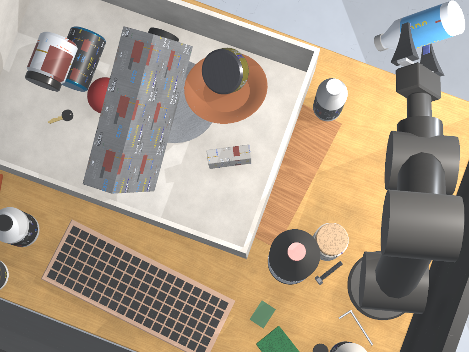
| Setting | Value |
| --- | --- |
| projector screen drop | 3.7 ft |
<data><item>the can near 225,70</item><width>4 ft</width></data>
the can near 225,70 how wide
About 0.3 ft, going by the photo. Is 4 ft a typo?
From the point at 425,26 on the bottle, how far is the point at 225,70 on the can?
1.2 ft
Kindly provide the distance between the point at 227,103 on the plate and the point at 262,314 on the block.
1.3 ft
